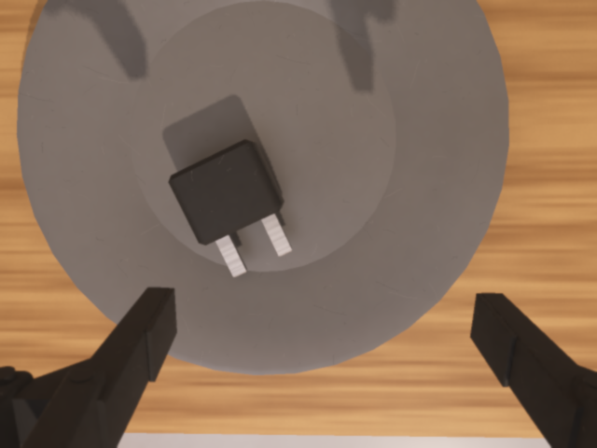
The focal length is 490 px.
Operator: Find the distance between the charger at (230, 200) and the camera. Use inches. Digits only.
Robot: 7.9
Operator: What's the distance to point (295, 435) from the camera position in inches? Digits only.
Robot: 9.5
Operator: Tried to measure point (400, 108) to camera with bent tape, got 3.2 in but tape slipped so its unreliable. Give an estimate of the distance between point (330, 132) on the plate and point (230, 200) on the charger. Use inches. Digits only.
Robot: 2.2
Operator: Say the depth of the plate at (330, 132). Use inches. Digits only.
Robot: 8.6
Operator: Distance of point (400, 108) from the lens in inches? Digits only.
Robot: 8.4
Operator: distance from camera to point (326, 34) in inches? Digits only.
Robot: 8.4
